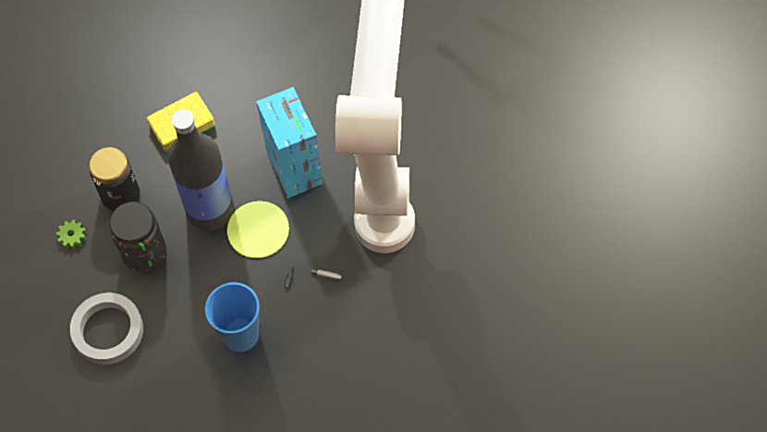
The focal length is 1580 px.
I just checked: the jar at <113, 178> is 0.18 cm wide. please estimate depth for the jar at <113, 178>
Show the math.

0.18 cm can't be right, so I'll go by the picture.
True size ≈ 6.1 cm
Endpoints: (94, 185), (131, 169)
Size in pixels = √((131 - 94)² + (185 - 169)²) = 40 px
Depth = focal length · true size / size in pixels = 1580 · 6.1 / 40 = 240.9 cm
